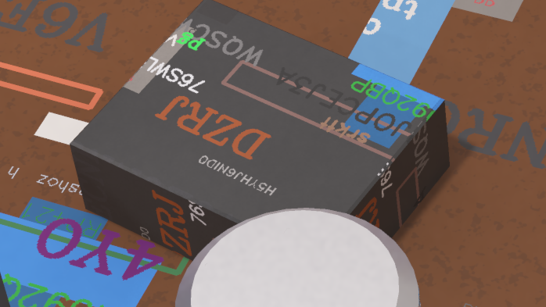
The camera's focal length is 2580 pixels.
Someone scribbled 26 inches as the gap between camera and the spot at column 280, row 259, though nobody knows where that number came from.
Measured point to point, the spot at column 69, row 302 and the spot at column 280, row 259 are 7 inches apart.
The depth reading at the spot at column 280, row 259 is 22 inches.
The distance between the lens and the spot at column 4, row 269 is 29 inches.
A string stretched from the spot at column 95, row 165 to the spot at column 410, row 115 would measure 4 inches.
